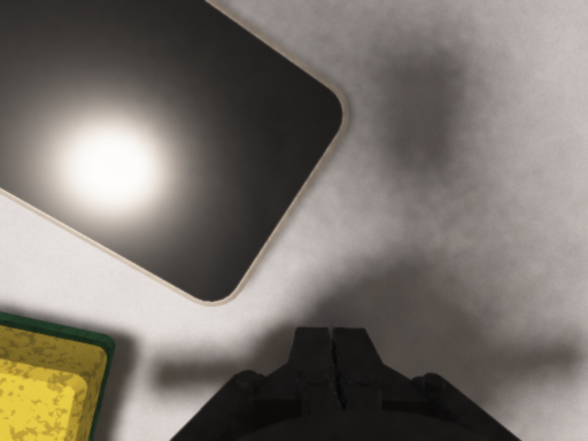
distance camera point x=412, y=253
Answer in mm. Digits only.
125
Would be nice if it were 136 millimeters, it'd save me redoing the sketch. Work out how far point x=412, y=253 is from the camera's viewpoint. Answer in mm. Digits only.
125
